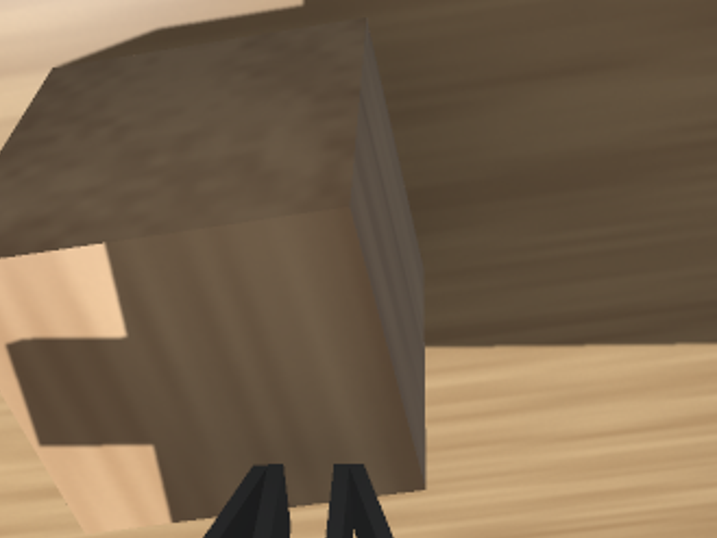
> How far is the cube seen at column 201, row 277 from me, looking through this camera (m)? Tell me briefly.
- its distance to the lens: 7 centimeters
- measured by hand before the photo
0.07 meters.
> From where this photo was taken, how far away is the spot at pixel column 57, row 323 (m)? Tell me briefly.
It's 0.073 meters away.
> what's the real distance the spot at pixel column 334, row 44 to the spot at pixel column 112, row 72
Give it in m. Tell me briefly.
I get 0.02 meters.
